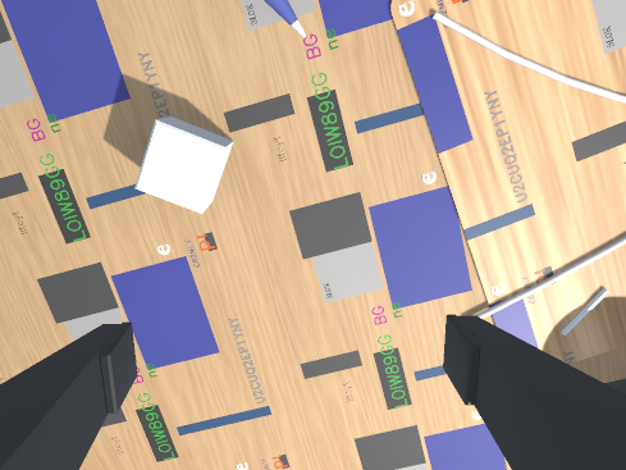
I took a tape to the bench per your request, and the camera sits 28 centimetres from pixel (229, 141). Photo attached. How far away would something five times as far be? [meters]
1.4 m
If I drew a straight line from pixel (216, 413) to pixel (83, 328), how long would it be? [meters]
0.1 m
